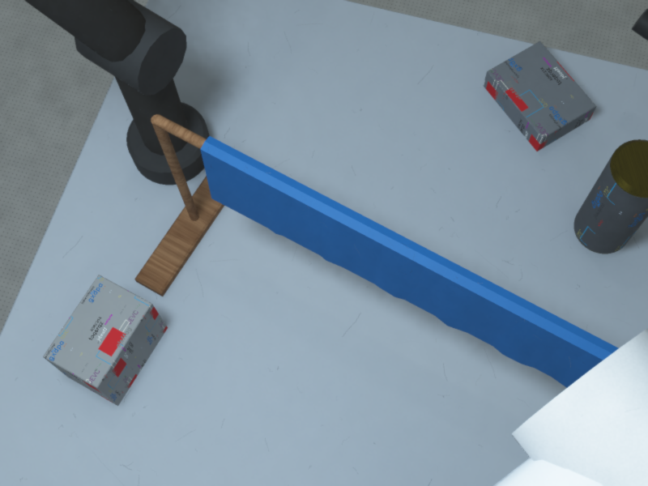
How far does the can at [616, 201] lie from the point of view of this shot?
74.4 cm

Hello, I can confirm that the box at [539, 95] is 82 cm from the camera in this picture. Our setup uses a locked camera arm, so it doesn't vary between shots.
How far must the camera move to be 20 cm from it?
62 cm

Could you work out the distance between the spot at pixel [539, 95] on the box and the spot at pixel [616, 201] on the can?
16.2 cm

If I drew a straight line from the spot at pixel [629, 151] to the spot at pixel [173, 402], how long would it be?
41.9 cm

